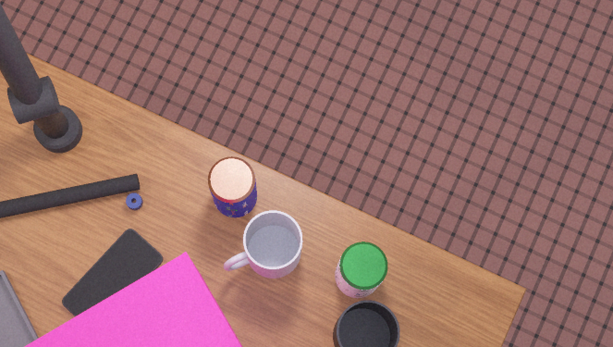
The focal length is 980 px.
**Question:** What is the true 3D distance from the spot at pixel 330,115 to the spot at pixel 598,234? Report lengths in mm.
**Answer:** Roughly 694 millimeters

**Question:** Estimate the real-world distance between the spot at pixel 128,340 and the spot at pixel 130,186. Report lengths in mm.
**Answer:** Roughly 318 millimeters

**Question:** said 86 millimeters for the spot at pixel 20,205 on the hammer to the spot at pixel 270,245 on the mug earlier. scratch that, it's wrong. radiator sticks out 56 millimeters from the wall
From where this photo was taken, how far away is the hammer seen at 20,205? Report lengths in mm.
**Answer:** Roughly 1429 millimeters

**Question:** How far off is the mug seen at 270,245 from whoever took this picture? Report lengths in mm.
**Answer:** Roughly 1447 millimeters

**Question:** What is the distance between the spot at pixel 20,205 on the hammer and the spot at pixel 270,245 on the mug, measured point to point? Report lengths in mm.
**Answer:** Roughly 374 millimeters

